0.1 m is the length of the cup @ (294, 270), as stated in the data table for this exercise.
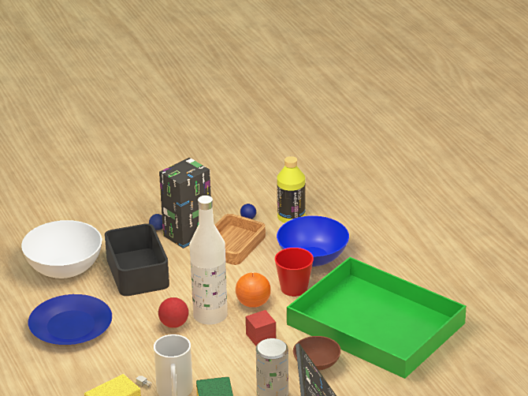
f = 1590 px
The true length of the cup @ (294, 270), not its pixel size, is 0.1 m.
